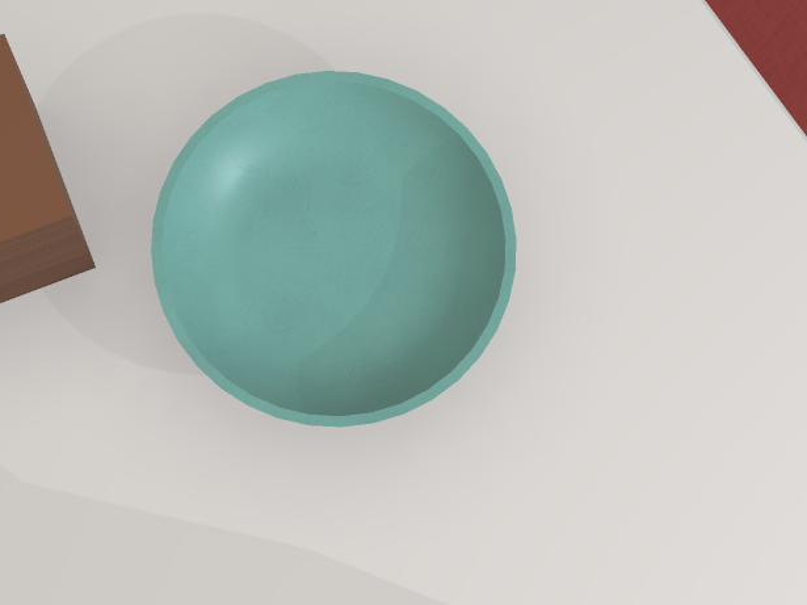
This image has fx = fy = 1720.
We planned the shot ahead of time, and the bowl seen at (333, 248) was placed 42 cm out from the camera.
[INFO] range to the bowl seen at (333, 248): 42 cm
